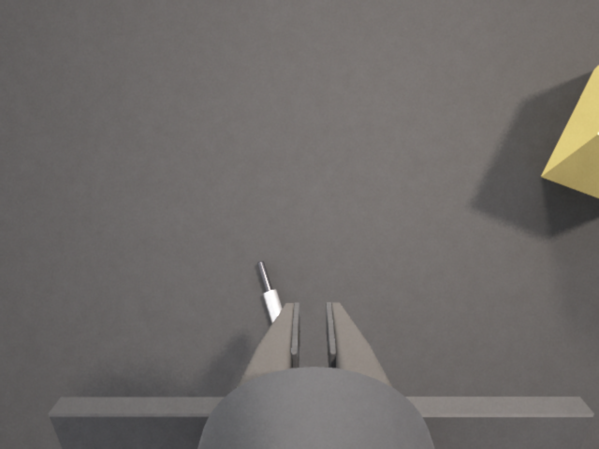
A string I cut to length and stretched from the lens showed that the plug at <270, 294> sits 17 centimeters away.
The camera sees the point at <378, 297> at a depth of 16.4 centimeters.
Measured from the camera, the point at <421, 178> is 16.7 centimeters away.
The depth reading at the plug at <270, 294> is 17 centimeters.
